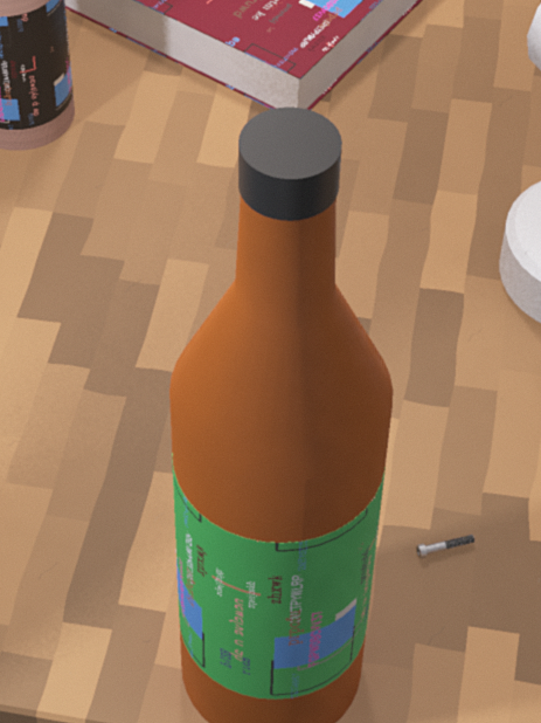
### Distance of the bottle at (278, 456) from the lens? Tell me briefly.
That's 22.1 inches.

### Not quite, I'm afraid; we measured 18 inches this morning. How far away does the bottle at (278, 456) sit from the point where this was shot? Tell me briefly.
The depth is 18 inches.

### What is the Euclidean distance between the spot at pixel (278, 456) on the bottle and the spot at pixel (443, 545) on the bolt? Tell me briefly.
I get 7.2 inches.

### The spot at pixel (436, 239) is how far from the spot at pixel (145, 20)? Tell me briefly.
It comes to 6.9 inches.

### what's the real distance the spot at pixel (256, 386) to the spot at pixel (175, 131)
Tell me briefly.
I get 13.3 inches.

